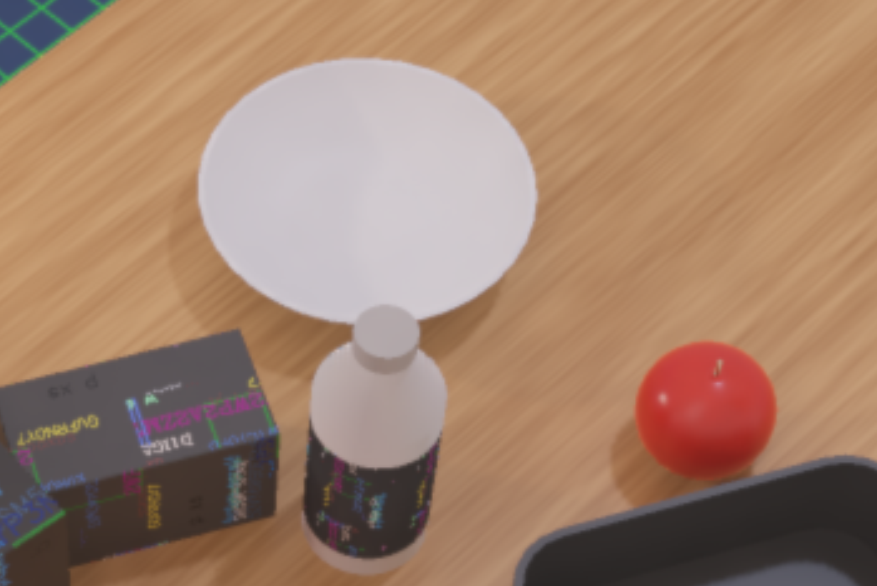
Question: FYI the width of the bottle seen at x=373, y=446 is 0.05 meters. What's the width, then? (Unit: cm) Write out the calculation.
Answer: Actual span ~ 5.0 cm (from the question)
Answer: 5.0 cm
